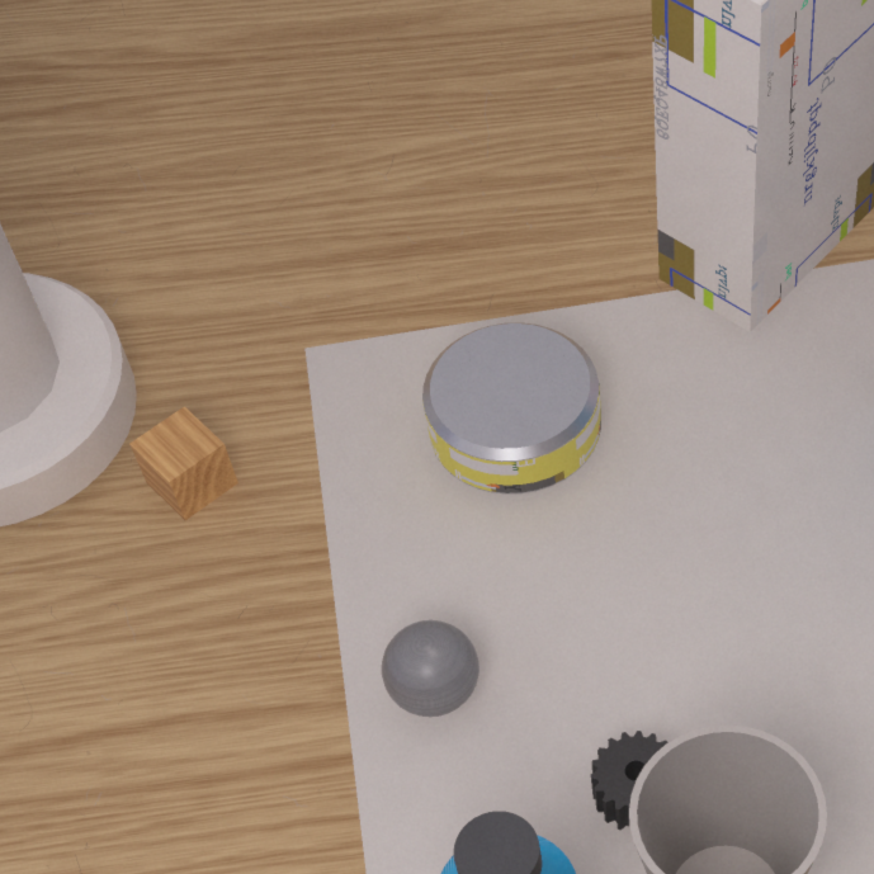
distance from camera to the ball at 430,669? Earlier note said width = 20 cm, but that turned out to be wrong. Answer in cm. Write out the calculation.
Actual size ≈ 4.1 cm
Edges: (382, 668), (478, 668)
Apparent size = 478 − 382 = 96 px
Focal length ≈ 1830 px
Distance from the camera = focal length × actual size / apparent size = 1830 × 4.1 / 96 = 78.2 cm
